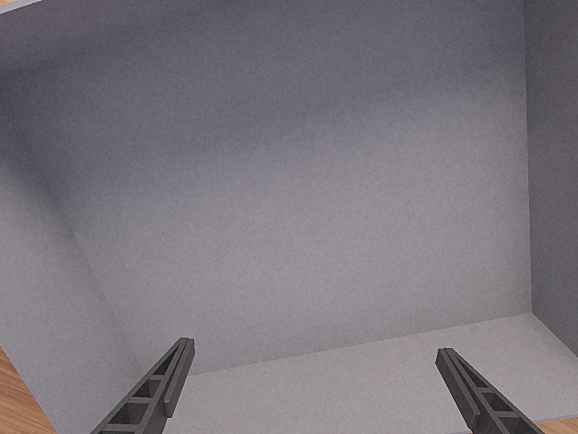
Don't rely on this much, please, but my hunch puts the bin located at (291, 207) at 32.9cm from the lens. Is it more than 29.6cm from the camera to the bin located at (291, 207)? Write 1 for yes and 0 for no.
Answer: 0
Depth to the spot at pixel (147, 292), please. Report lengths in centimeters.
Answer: Depth: 27.2cm.
